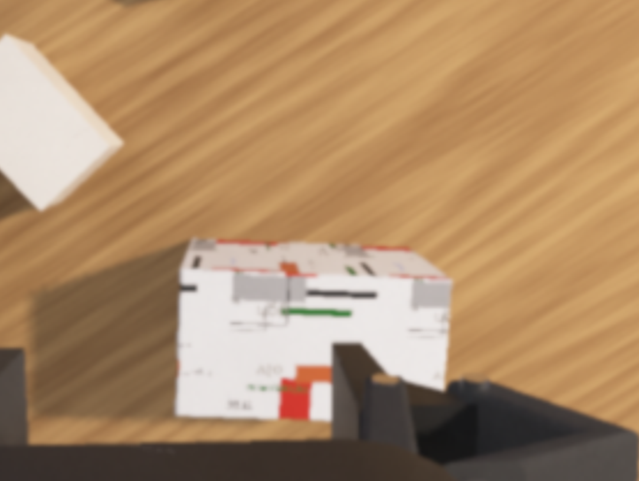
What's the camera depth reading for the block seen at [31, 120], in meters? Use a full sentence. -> The block seen at [31, 120] sits 0.267 m from the camera.
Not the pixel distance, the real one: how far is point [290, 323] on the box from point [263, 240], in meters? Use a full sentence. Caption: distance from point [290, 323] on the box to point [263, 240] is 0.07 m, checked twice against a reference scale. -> The straight-line distance between point [290, 323] on the box and point [263, 240] is 0.07 m.
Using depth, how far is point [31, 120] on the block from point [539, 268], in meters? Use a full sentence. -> A straight line from point [31, 120] on the block to point [539, 268] would be 0.223 m long.
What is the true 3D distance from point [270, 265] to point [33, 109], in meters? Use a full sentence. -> Going straight from point [270, 265] to point [33, 109] covers 0.107 m.
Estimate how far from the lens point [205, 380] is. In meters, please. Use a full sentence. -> The z-distance from the camera to point [205, 380] is 0.256 m.
